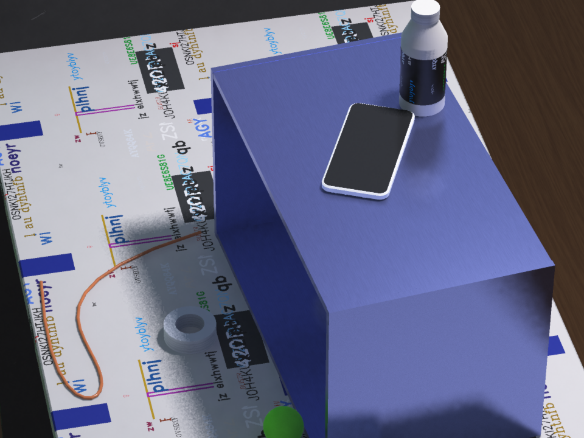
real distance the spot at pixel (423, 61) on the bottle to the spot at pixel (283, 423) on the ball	0.4 m.
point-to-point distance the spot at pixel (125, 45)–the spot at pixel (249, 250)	0.4 m.
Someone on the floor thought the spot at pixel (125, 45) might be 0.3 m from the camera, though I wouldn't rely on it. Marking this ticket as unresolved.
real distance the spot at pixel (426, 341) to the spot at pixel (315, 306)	0.3 m.
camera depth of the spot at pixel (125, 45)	3.4 m.
